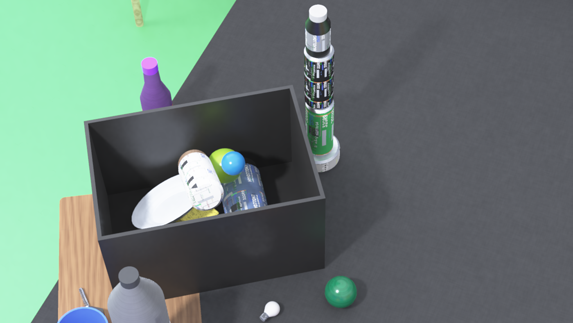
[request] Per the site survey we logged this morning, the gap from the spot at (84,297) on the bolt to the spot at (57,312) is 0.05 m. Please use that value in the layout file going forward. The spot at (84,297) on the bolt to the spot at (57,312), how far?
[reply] 0.05 m
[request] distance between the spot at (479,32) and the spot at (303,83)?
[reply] 0.38 m
